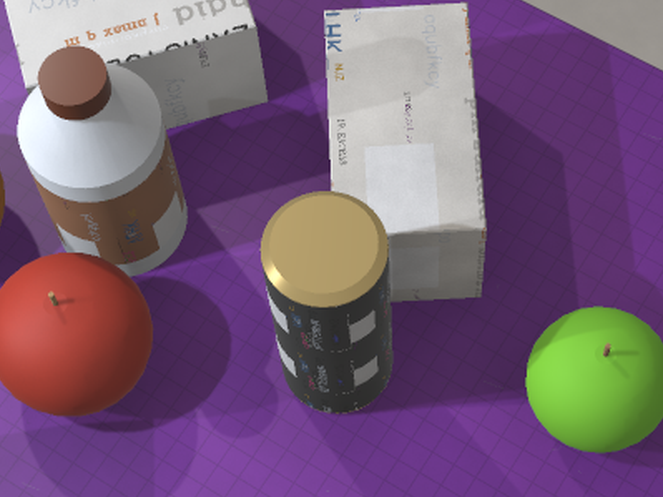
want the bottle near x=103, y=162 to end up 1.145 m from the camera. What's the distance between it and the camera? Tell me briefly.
0.755 m from the camera.
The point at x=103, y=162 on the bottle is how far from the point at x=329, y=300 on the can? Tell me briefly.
0.133 m
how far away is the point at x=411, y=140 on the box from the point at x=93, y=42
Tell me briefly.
approx 0.163 m
